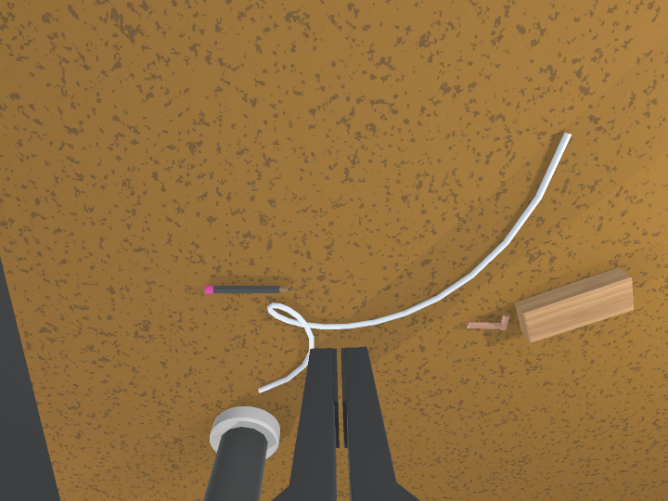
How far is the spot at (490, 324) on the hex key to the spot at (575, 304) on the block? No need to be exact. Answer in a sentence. The segment joining the spot at (490, 324) on the hex key and the spot at (575, 304) on the block has a length of 9cm.
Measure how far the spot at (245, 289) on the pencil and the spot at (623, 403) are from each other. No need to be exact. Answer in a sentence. The 3D distance between the spot at (245, 289) on the pencil and the spot at (623, 403) comes to 52cm.
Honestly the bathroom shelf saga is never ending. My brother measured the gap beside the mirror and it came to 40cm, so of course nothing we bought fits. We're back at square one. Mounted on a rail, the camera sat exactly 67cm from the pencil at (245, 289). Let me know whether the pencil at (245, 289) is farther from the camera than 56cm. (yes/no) yes
